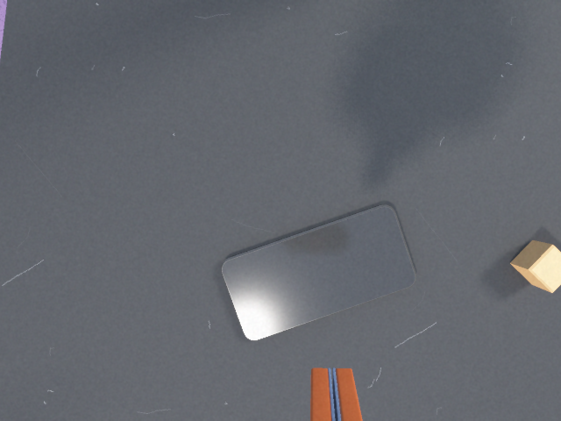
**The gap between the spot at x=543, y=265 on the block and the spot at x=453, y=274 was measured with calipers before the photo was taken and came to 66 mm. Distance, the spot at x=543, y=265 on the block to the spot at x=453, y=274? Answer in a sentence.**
The Euclidean distance from the spot at x=543, y=265 on the block to the spot at x=453, y=274 measures 66 mm.

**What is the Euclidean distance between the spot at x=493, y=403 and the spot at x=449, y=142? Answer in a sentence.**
Between the spot at x=493, y=403 and the spot at x=449, y=142, the distance is 230 mm.

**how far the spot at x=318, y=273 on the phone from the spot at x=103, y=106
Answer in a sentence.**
The Euclidean distance from the spot at x=318, y=273 on the phone to the spot at x=103, y=106 measures 223 mm.

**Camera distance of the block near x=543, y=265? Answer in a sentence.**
Seen from the camera, the block near x=543, y=265 lies at a depth of 240 mm.

